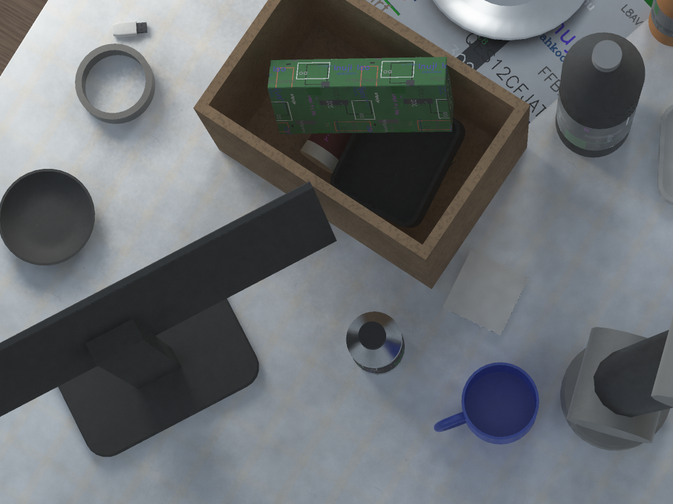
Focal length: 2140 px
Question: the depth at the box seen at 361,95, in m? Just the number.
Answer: 2.29

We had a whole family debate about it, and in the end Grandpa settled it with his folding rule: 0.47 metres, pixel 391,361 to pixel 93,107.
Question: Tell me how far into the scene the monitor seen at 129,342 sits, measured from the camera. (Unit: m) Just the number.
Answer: 2.2

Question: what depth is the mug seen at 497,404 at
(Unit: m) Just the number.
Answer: 2.43

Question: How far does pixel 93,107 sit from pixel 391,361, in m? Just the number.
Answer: 0.47

